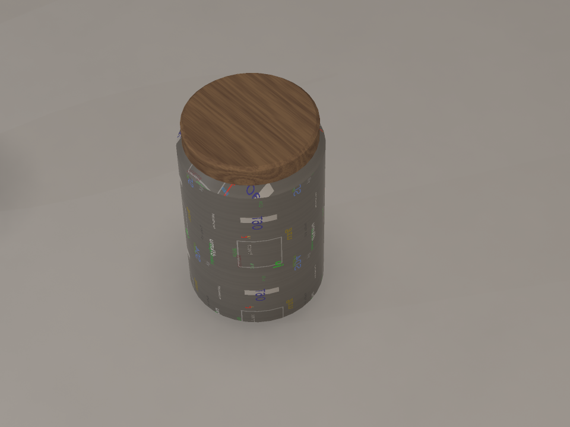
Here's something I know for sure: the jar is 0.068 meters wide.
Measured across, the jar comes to 0.068 meters.
